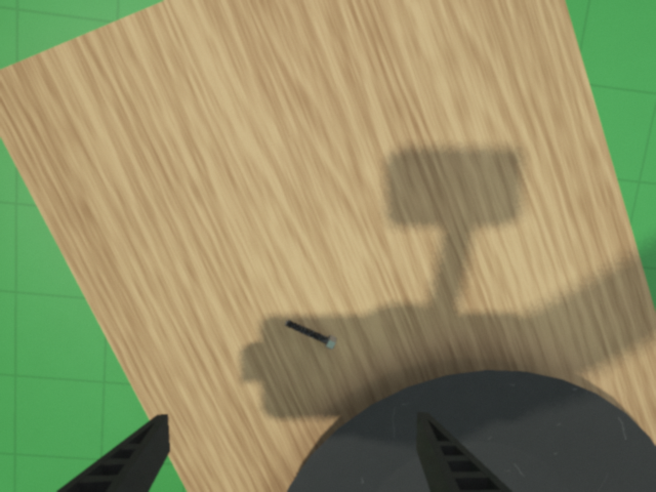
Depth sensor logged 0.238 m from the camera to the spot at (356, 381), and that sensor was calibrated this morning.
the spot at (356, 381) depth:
0.238 m.
